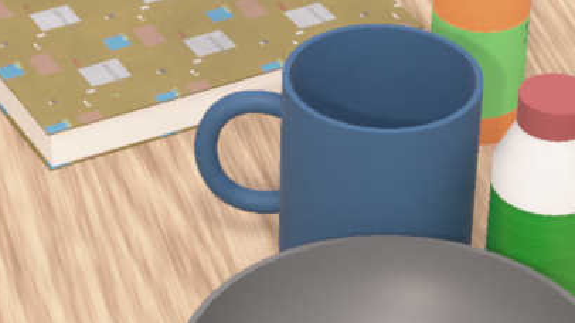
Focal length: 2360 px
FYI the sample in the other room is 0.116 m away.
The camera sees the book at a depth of 1.13 m.
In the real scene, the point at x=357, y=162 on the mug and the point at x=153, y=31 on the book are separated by 0.209 m, point to point.
